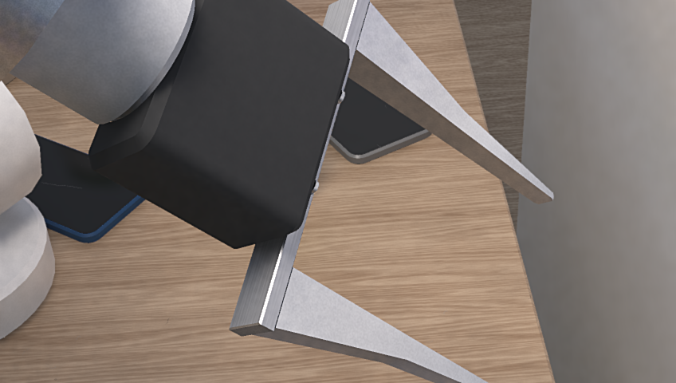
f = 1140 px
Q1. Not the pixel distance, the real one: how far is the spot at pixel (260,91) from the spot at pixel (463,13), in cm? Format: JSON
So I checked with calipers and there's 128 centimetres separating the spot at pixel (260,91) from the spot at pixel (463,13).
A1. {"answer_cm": 128}

